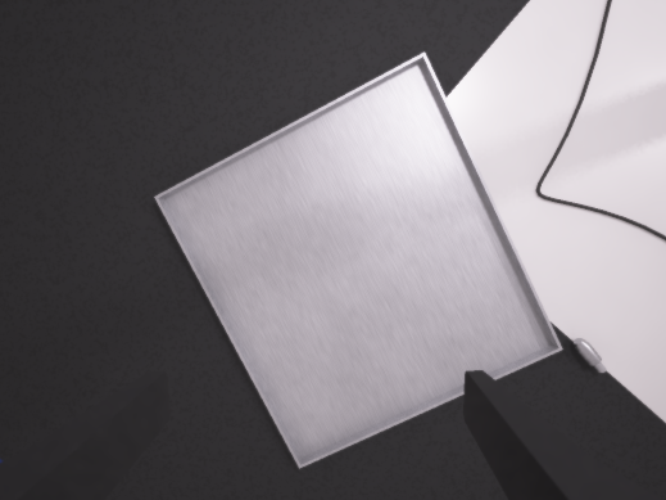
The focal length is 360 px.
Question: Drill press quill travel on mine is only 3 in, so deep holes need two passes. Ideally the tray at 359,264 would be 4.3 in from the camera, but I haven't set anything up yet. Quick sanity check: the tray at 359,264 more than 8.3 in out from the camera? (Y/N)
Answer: Y

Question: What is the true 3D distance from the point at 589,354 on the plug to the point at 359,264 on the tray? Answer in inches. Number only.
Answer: 9.6

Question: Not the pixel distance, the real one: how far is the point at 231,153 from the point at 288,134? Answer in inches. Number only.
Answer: 2.4

